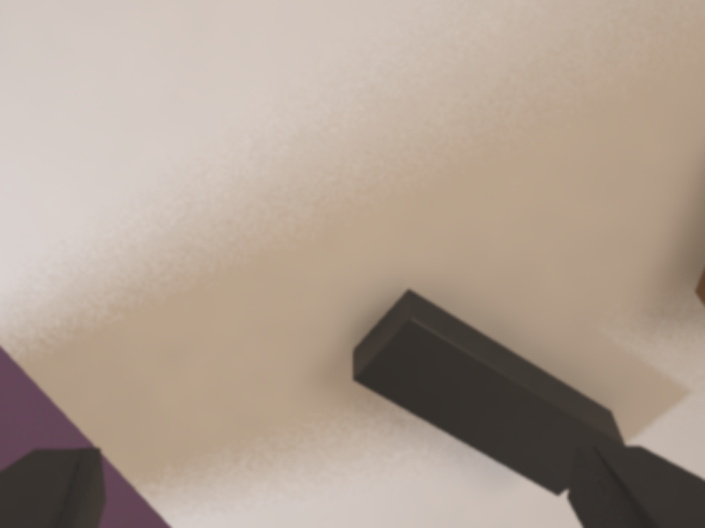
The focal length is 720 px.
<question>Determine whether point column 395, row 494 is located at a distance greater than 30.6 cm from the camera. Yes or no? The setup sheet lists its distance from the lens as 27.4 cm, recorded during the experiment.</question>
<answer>No.</answer>
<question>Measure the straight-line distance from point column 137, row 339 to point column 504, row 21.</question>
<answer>15.1 cm.</answer>
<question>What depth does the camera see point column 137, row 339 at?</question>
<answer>23.9 cm.</answer>
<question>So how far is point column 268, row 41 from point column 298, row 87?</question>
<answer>1.5 cm.</answer>
